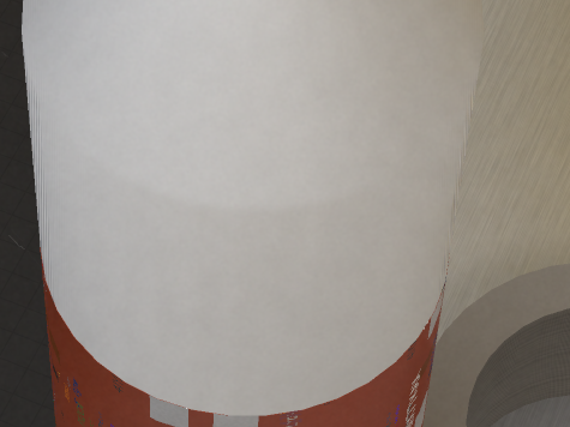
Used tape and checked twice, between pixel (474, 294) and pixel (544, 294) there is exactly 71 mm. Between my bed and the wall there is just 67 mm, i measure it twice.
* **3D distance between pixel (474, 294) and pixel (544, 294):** 71 mm
